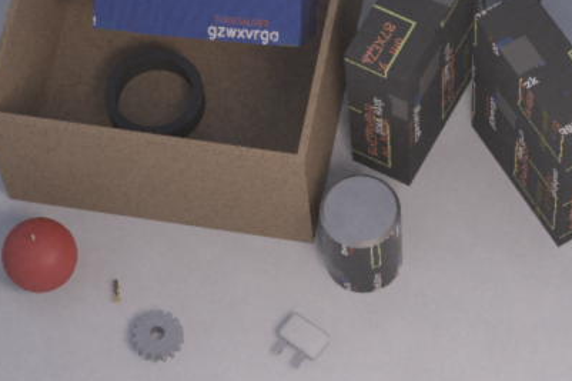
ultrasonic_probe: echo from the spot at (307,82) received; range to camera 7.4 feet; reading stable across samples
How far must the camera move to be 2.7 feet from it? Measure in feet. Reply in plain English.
That comes to 4.7 feet.
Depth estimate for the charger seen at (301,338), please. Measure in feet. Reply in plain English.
6.9 feet from the camera.
